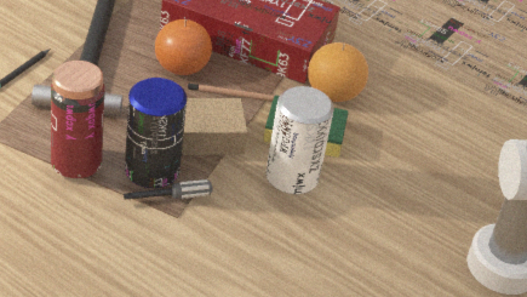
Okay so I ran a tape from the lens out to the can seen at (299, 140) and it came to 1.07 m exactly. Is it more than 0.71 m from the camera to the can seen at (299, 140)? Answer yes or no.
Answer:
yes
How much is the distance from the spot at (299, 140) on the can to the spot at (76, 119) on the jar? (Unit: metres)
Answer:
0.22 m
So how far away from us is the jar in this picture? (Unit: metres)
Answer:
1.04 m
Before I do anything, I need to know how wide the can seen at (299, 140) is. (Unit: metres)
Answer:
0.05 m
